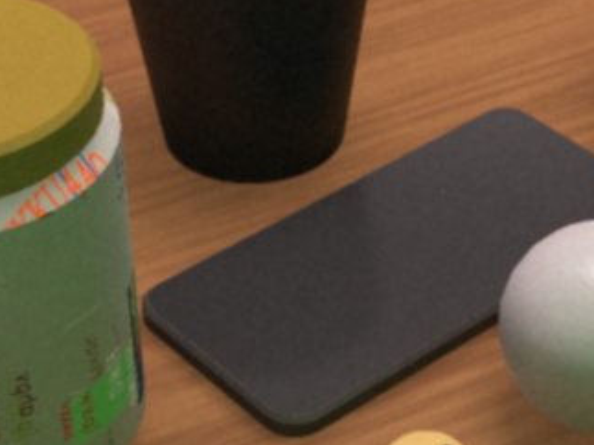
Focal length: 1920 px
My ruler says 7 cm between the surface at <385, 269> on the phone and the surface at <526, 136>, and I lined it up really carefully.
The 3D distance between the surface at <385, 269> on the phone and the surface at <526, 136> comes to 7 cm.
